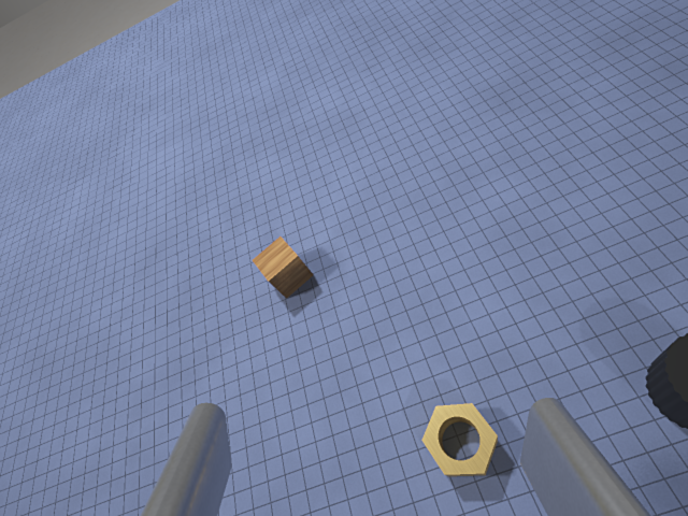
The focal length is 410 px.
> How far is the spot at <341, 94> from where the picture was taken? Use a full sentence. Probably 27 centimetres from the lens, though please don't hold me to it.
The camera is separated from the spot at <341, 94> by 40.1 centimetres.
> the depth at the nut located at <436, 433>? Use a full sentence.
The range from the camera to the nut located at <436, 433> is 20.8 centimetres.
